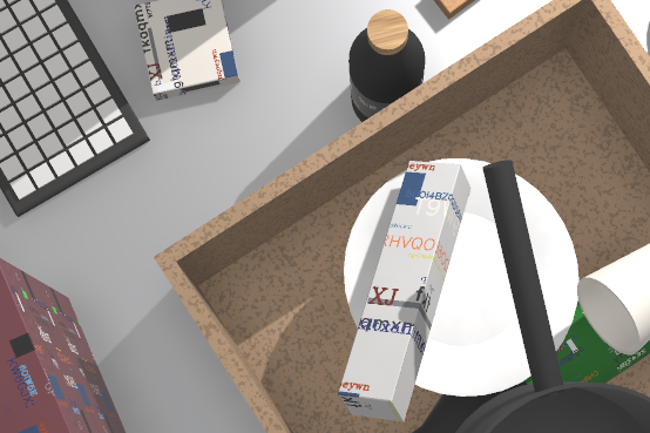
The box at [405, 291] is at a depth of 1.33 m.
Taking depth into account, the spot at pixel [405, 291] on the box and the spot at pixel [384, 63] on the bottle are 0.17 m apart.
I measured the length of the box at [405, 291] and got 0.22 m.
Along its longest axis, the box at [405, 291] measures 0.22 m.
